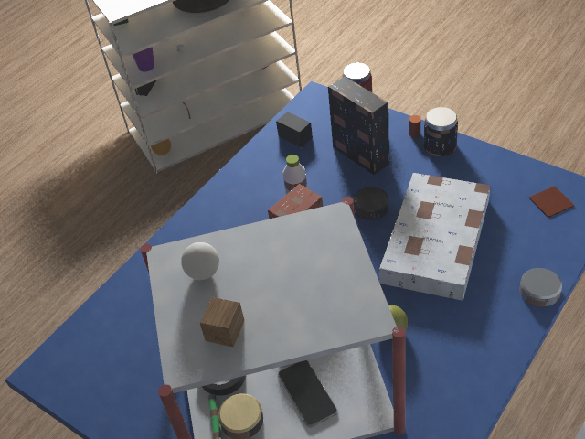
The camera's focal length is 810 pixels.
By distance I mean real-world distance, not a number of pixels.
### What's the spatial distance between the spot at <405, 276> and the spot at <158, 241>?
0.61 m

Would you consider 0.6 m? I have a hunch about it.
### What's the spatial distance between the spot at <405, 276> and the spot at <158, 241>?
0.61 m

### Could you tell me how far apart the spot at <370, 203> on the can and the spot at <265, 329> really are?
0.66 m

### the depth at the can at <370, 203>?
1.92 m

